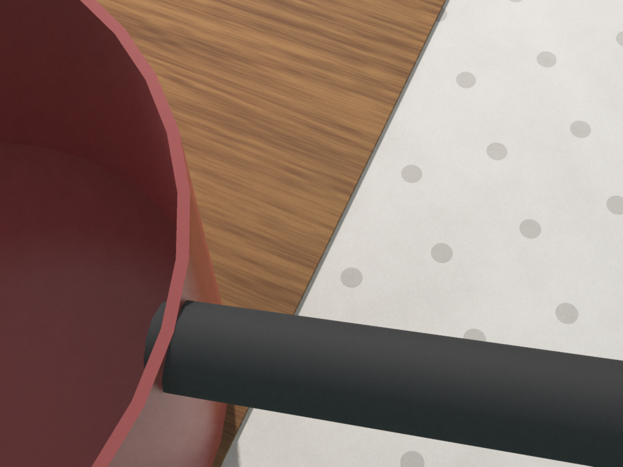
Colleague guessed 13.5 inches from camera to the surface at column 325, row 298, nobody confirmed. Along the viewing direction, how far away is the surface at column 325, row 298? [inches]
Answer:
The camera depth at the surface at column 325, row 298 is 12.7 inches.
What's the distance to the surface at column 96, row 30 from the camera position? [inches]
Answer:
The distance from the camera to the surface at column 96, row 30 is 9.5 inches.
